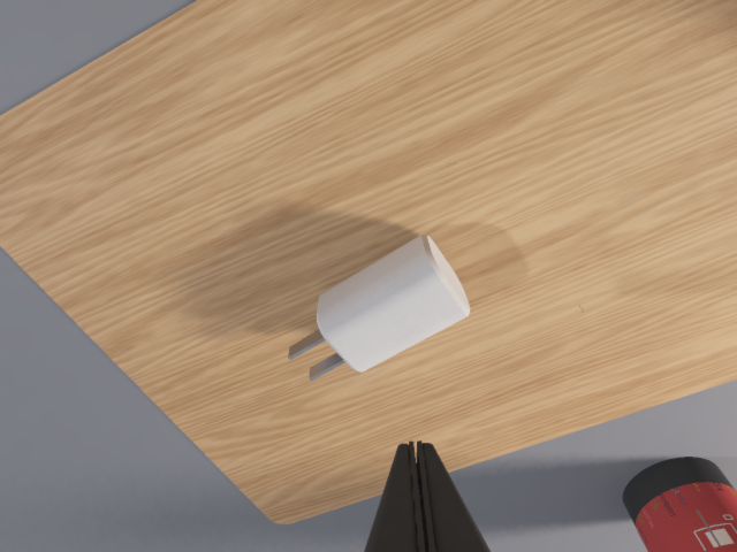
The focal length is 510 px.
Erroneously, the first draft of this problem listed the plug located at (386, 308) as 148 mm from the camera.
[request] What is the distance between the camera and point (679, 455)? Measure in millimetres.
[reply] 257 mm.
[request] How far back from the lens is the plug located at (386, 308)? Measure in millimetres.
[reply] 171 mm.
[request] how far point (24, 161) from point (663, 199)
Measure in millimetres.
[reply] 221 mm.
